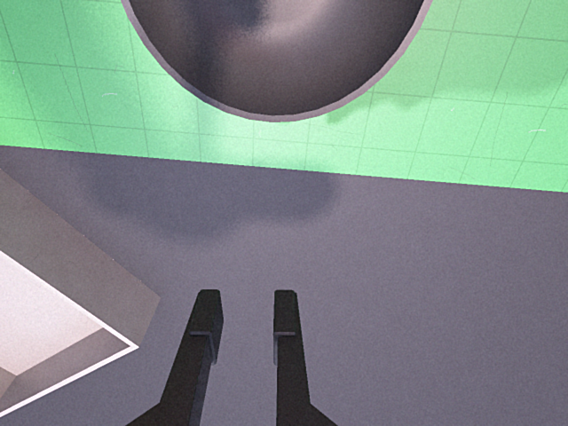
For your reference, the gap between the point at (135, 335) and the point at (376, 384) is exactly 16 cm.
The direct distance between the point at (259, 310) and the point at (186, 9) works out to 15 cm.
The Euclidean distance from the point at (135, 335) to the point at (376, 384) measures 16 cm.
